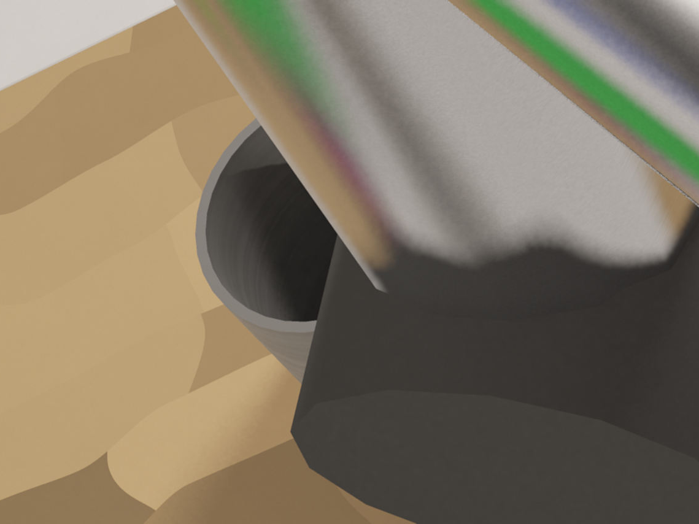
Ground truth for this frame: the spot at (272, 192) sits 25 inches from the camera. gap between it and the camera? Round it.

25 inches

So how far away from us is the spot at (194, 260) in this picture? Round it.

about 28 inches

